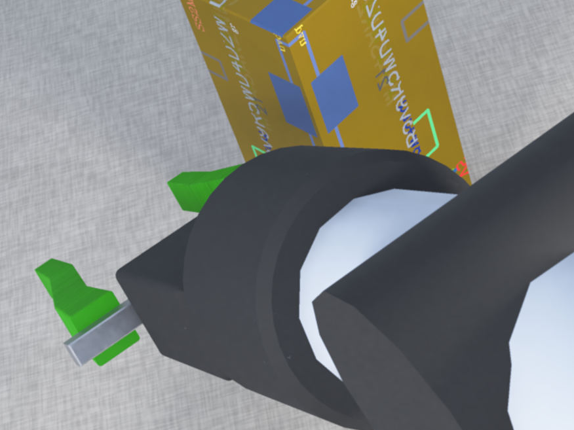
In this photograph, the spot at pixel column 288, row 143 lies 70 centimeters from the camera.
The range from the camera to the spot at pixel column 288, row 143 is 70 centimeters.
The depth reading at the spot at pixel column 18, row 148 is 92.9 centimeters.
